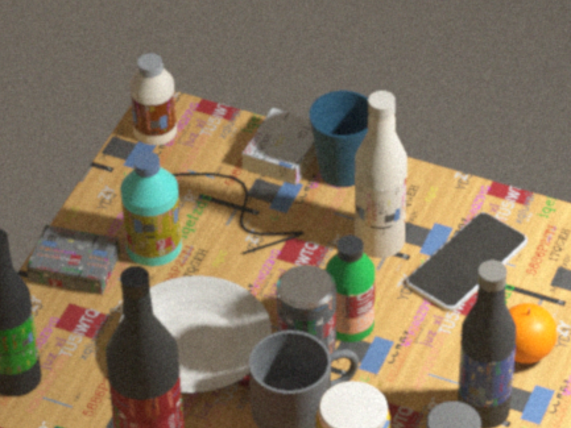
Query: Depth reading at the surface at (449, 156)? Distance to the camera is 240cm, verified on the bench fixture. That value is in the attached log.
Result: The z-distance from the camera to the surface at (449, 156) is 240cm.
